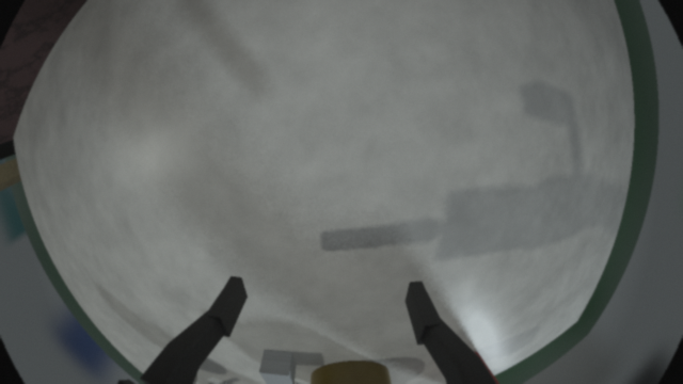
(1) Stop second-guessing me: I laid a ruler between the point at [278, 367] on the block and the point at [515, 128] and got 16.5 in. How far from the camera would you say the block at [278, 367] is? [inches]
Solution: 9.9 in
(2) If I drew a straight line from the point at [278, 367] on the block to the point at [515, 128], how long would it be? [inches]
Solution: 16.5 in
